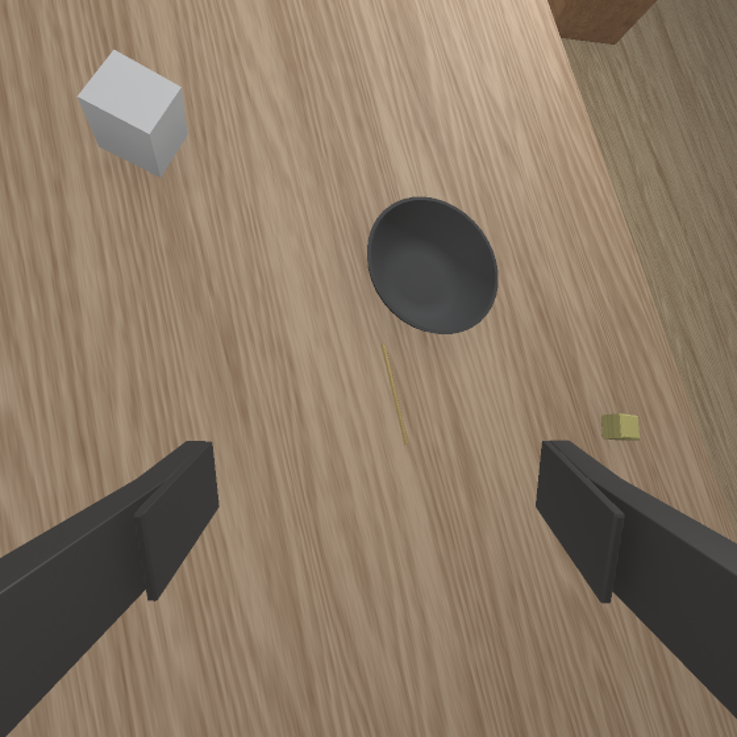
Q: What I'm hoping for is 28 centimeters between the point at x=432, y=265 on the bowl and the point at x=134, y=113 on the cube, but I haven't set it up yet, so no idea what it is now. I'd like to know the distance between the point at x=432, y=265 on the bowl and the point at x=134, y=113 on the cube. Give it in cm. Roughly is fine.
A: 24
